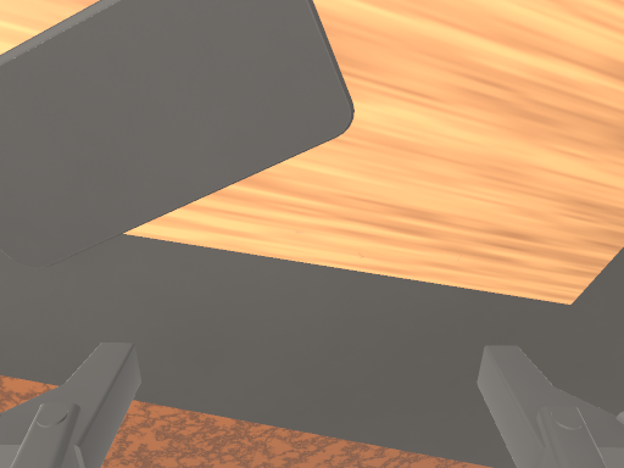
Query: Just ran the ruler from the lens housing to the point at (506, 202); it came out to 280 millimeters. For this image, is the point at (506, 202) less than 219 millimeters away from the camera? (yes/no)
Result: No
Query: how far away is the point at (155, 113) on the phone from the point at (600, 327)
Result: About 369 millimeters
